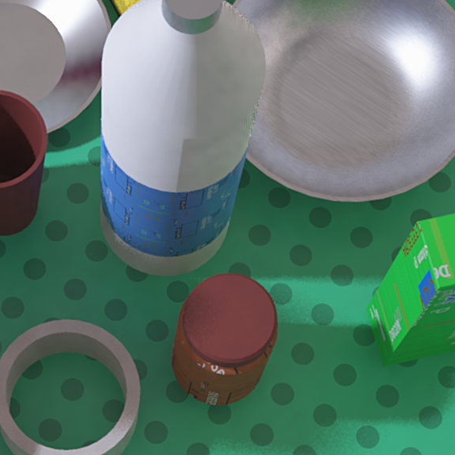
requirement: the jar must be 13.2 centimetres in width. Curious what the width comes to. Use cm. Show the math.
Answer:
Depth ≈ 91.7 cm
Edge pixels: (178, 320), (269, 357)
Size in the image = sqrt((269 - 178)^2 + (357 - 320)^2) = 98 px
Focal length ≈ 1530 px
Real size = depth * size in the image / focal length = 91.7 * 98 / 1530 = 5.9 cm
